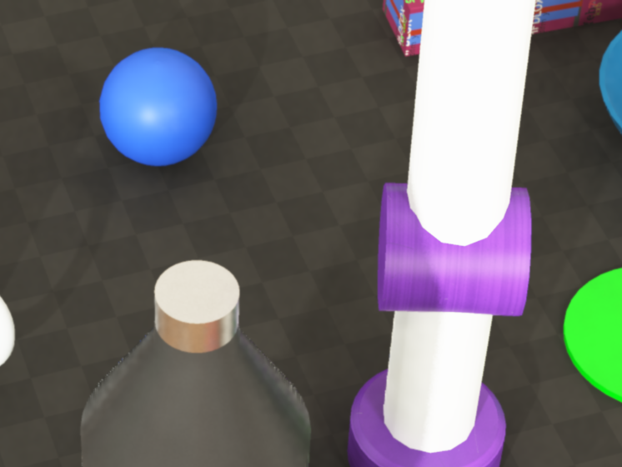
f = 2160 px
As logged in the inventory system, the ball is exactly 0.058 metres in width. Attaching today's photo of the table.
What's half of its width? That comes to 0.029 metres.
